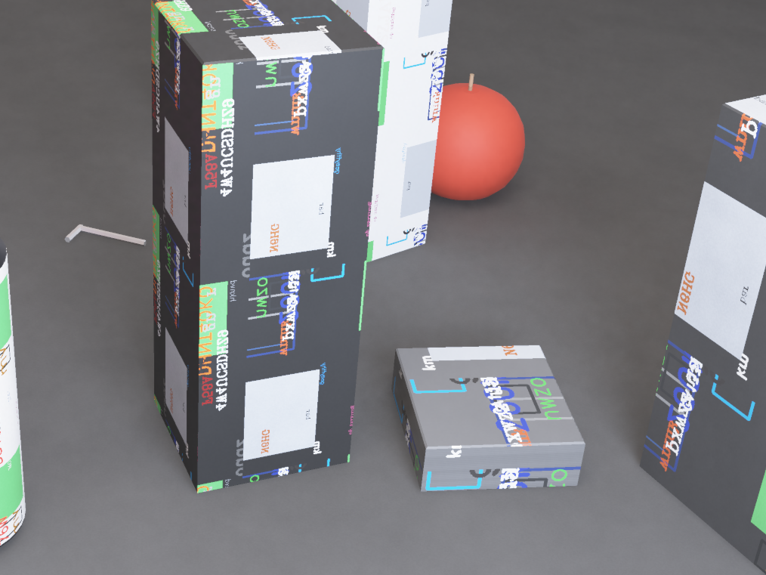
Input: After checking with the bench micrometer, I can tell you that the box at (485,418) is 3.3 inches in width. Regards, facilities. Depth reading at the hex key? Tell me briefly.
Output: Depth: 32.7 inches.
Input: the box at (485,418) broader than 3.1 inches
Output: yes
